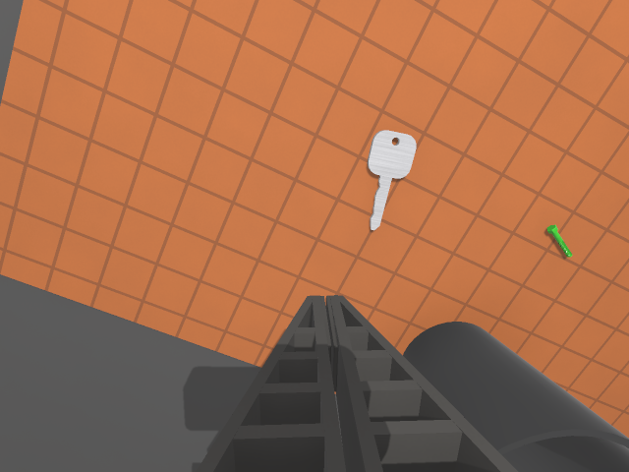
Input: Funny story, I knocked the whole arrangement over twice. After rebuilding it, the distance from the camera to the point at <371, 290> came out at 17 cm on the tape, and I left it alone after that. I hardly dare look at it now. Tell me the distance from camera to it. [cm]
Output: 17
